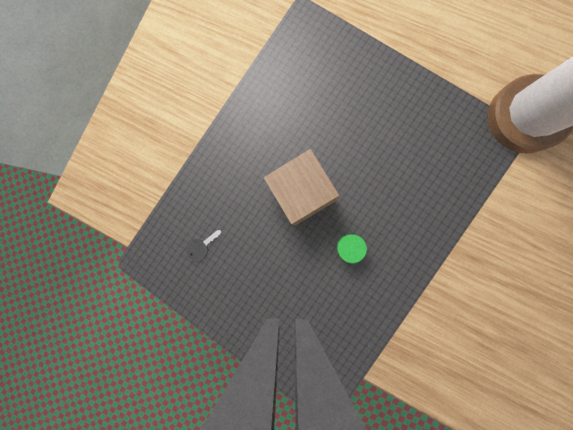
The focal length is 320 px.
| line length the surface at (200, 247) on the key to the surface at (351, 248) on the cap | 19.3 cm. |
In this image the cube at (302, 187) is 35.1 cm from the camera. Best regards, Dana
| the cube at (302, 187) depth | 35.1 cm. |
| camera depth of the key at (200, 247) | 41.8 cm. |
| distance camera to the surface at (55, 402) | 116.4 cm. |
